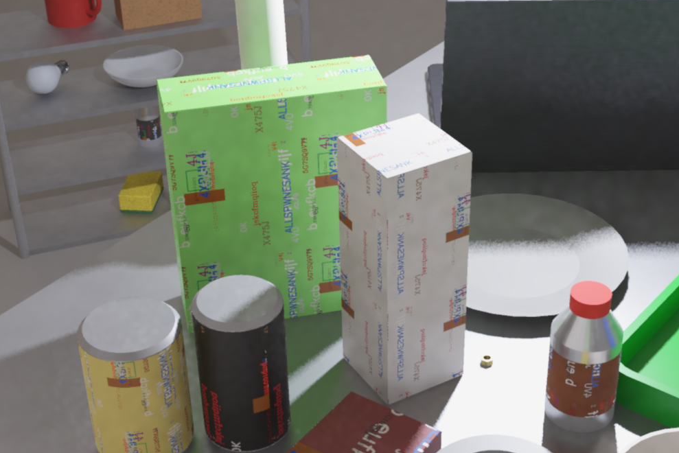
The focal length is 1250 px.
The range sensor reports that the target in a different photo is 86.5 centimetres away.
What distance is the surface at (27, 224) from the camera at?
243.7 centimetres.
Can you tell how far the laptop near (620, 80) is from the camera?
117.7 centimetres.
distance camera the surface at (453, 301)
95.9 centimetres.
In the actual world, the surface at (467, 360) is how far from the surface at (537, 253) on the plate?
16.6 centimetres.
